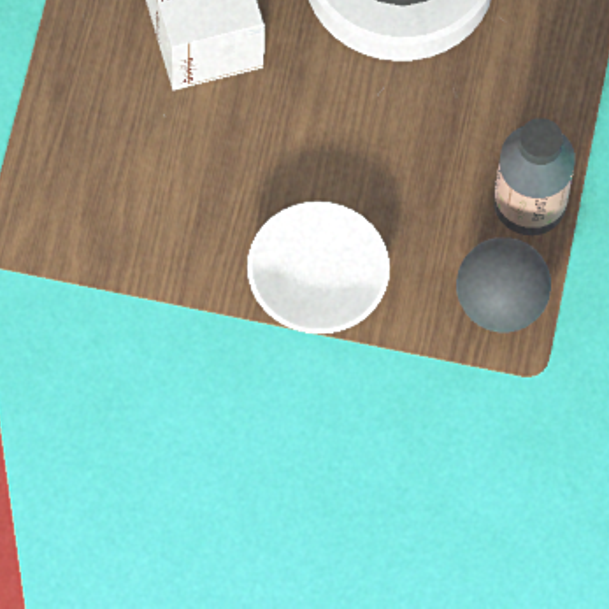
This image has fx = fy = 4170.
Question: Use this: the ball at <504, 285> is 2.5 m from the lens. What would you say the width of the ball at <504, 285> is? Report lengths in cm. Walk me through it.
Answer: Depth: about 250.0 cm (as stated)
Edge pixels: (457, 284), (550, 284)
Apparent span = 550 - 457 = 93 px
Real span = depth * apparent span / focal length = 250.0 * 93 / 4170 = 5.6 cm
